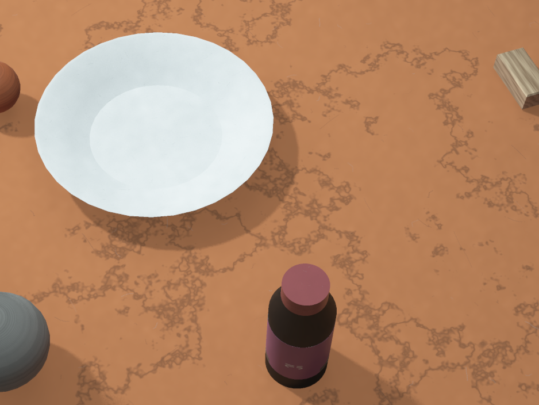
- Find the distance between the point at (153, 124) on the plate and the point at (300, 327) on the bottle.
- Roughly 26.2 cm
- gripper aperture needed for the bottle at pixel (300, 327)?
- Roughly 4.3 cm
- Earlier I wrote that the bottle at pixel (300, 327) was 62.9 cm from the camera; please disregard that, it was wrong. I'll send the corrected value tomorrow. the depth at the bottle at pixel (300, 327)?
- Roughly 62.8 cm
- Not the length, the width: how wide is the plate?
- Roughly 18.6 cm
